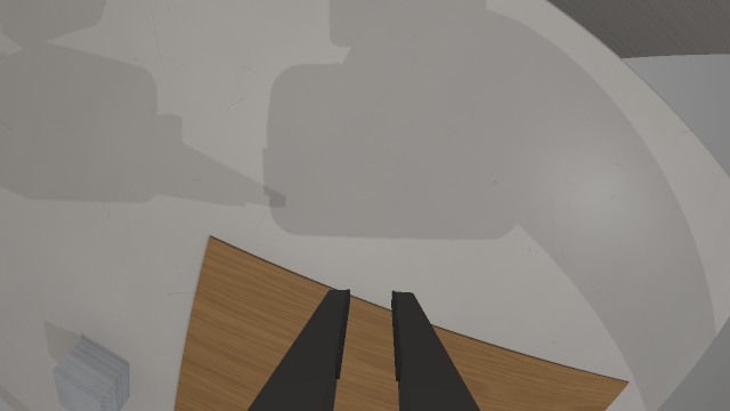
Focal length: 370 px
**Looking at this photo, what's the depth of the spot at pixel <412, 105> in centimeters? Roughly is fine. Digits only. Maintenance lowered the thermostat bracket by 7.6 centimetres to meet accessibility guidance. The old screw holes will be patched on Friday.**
15

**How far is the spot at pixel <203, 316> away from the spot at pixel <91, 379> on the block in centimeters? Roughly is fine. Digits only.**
10

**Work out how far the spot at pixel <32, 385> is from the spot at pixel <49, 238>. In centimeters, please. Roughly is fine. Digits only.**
20

